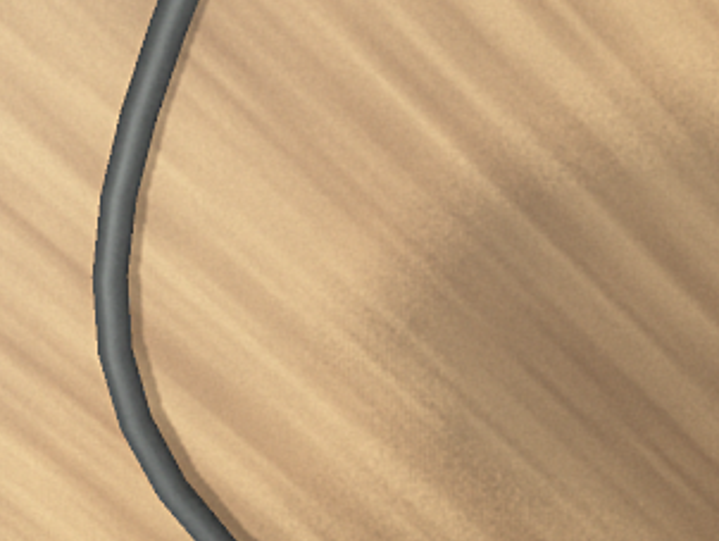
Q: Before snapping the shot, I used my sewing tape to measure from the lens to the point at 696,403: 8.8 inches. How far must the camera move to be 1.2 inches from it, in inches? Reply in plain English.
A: It works out to 7.6 inches.
